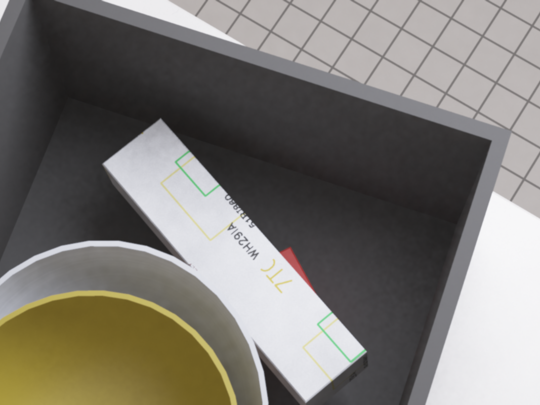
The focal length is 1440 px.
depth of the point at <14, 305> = 0.84 meters
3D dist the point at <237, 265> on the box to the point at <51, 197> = 0.17 meters
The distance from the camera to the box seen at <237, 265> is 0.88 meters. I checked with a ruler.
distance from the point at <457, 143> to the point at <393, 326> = 0.17 meters
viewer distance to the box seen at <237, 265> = 0.88 meters
